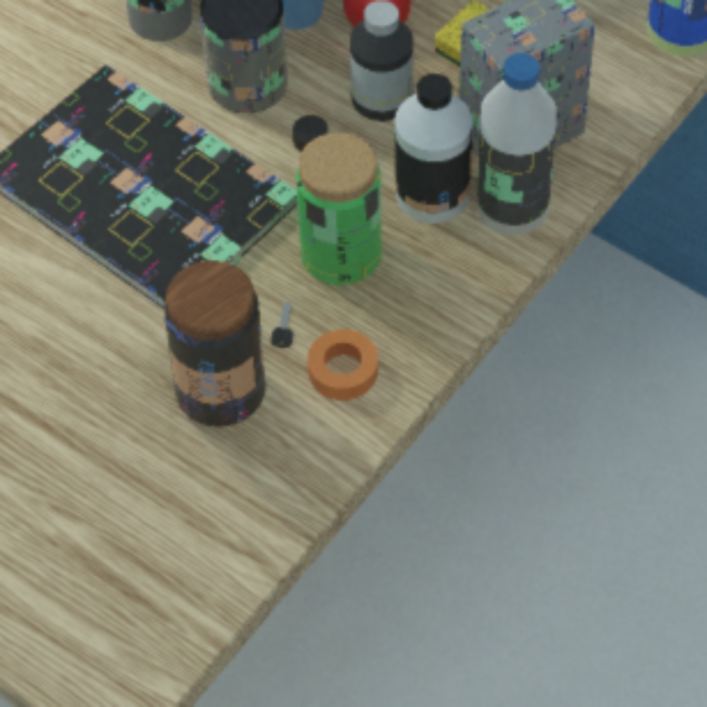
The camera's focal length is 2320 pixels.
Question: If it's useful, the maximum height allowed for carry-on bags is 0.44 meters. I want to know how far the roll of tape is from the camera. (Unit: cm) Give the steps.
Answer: Real span ≈ 5.6 cm
Opposite edges: (309, 365), (376, 365)
Span in pixels = 376 - 309 = 67 px
Distance = focal length * real span / span in pixels = 2320 * 5.6 / 67 = 193.9 cm
